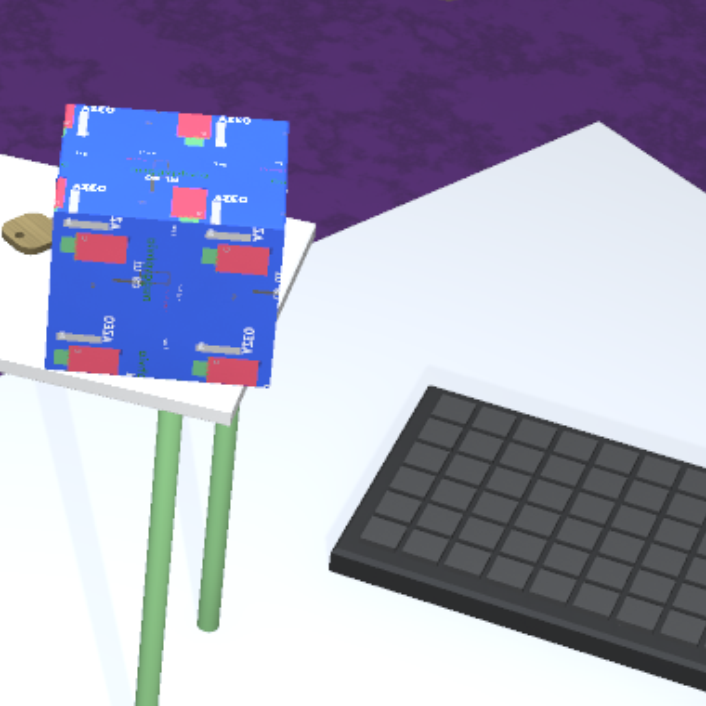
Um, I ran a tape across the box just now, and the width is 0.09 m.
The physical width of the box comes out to 0.09 m.
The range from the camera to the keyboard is 1.76 m.
